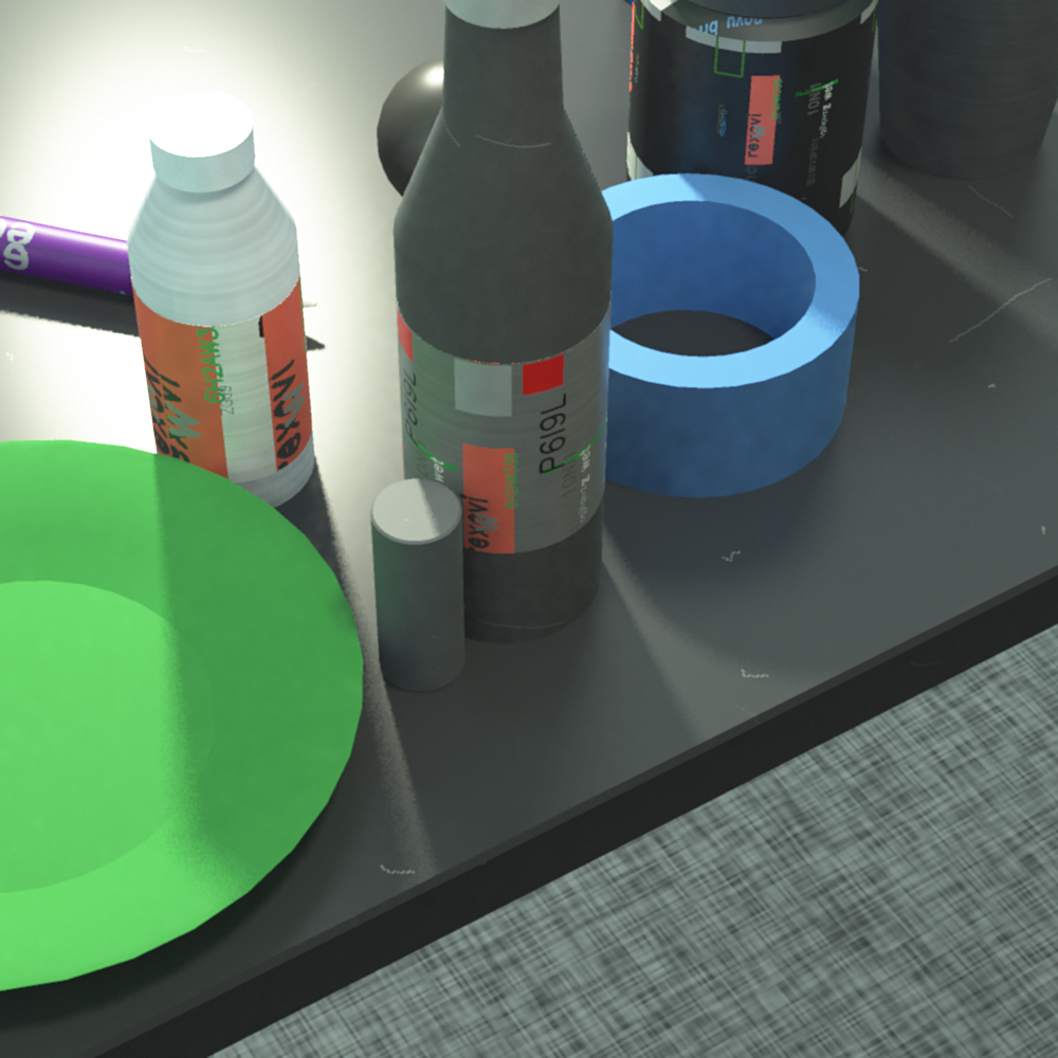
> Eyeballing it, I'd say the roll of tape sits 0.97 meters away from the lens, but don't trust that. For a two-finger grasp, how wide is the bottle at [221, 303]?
I'd estimate 0.05 meters.
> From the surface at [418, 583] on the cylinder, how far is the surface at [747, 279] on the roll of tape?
approx 0.198 meters
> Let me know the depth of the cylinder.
0.747 meters.
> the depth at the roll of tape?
The depth is 0.883 meters.
